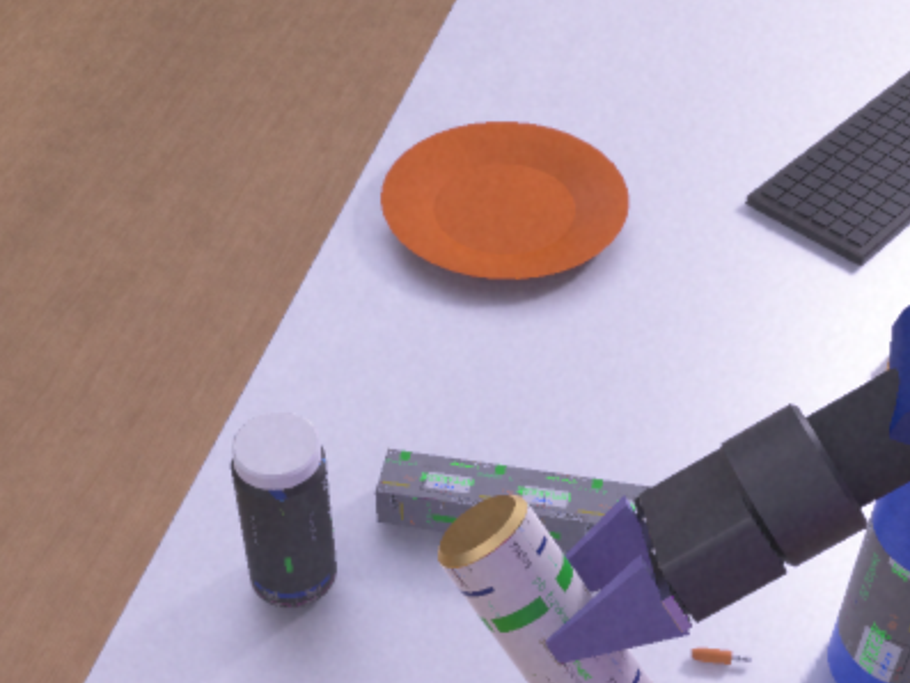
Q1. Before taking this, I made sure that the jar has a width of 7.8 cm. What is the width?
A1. The span of the jar from edge to edge is 7.8 cm.

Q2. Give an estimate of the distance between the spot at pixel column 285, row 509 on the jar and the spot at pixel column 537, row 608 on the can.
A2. A straight line from the spot at pixel column 285, row 509 on the jar to the spot at pixel column 537, row 608 on the can would be 37.2 cm long.

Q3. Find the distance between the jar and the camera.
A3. The z-distance from the camera to the jar is 119.3 cm.

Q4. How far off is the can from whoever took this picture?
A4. Relative to the camera, the can sits at a depth of 87.8 cm.

